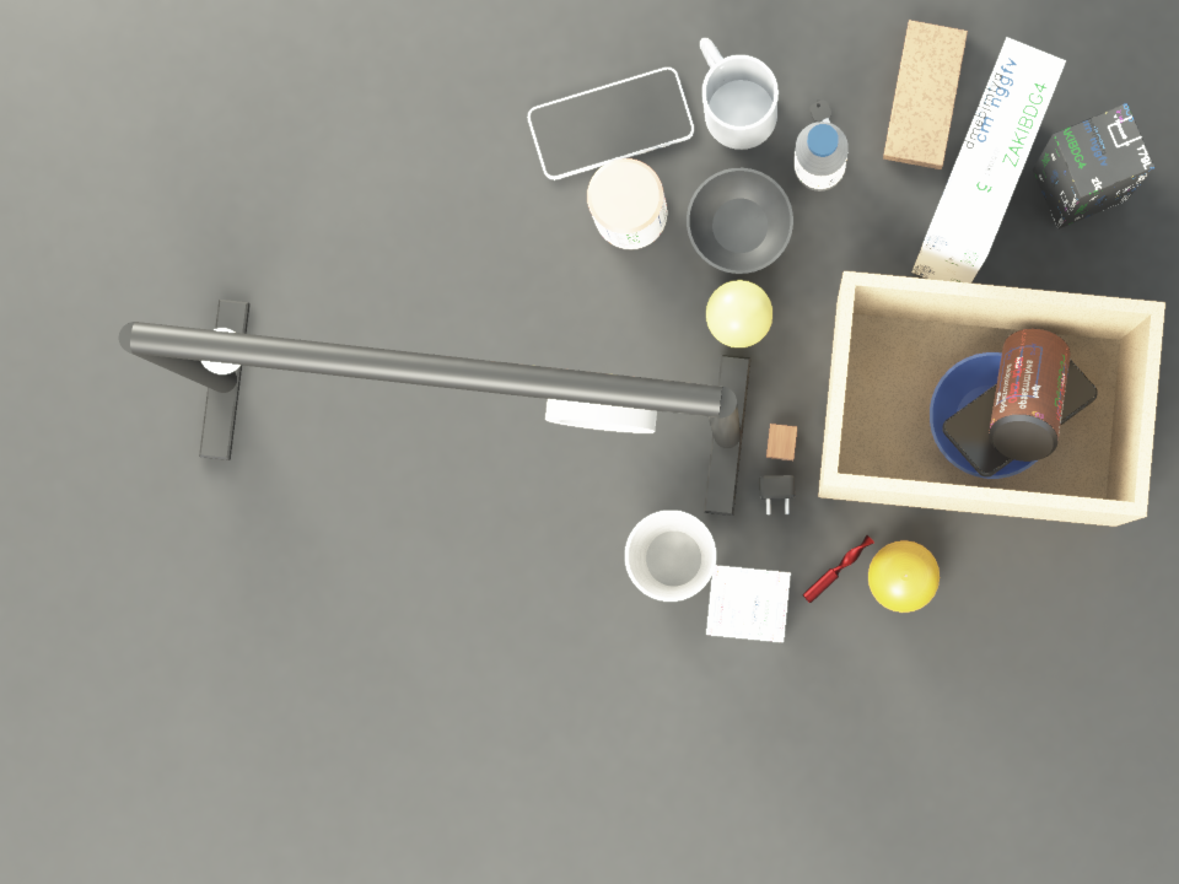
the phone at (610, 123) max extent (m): 0.16
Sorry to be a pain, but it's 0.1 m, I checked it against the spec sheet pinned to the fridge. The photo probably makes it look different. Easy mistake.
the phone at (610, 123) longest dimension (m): 0.1
